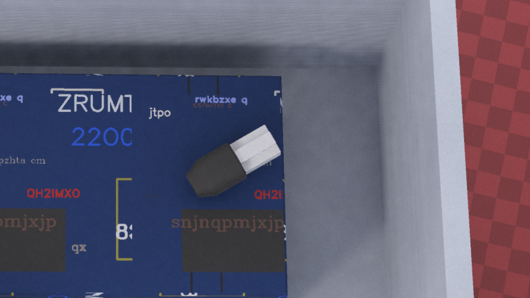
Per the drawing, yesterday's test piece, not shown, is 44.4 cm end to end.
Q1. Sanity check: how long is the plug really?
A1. Probably 3.4 cm.

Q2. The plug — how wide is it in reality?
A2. It measures about 1.4 cm.

